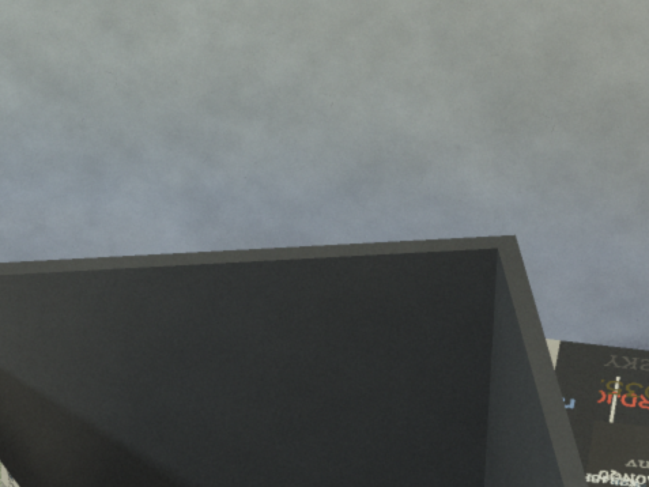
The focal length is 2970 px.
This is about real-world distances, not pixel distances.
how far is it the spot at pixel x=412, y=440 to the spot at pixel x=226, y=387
Looks like 0.12 m.
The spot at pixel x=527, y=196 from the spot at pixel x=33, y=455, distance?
It comes to 0.48 m.
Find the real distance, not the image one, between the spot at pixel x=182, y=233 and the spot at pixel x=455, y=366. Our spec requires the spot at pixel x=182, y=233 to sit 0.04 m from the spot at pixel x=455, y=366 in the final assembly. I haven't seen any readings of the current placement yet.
About 0.45 m apart.
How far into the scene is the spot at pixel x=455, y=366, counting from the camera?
The spot at pixel x=455, y=366 sits about 1.79 m away.
